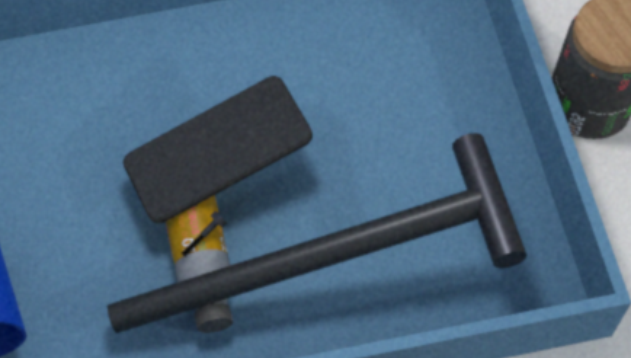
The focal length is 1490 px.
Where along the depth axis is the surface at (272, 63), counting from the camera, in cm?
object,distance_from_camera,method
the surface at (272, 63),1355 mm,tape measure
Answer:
135.5 cm
